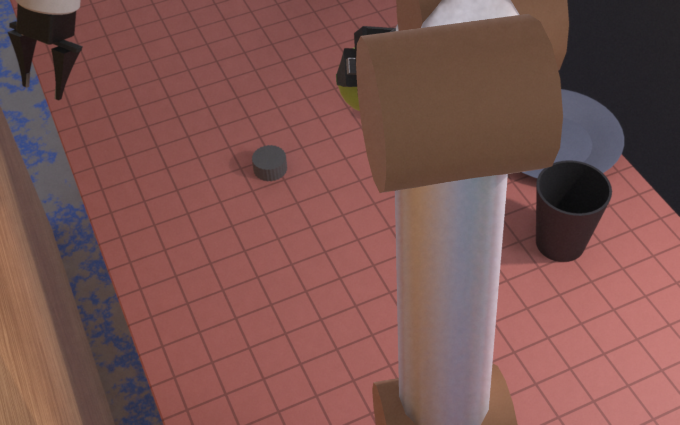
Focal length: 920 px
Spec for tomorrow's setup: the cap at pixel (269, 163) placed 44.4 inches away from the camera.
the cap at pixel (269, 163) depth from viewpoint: 47.5 inches.
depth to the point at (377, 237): 45.3 inches.
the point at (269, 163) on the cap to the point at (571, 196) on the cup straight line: 15.3 inches.
